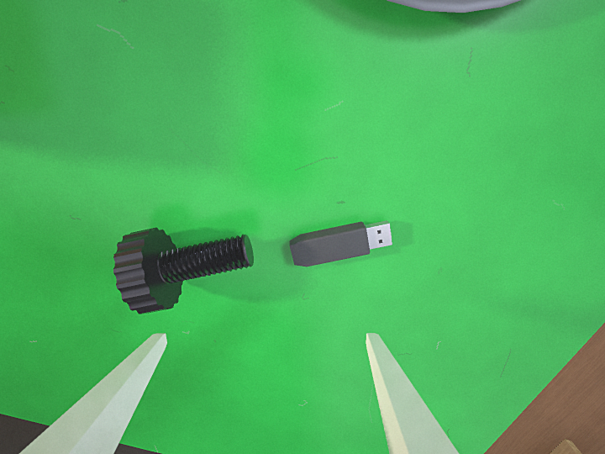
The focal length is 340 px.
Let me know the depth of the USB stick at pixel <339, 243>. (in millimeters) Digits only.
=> 166
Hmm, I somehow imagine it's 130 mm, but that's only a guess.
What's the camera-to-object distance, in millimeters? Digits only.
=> 166
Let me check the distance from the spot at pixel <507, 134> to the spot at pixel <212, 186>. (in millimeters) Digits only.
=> 142
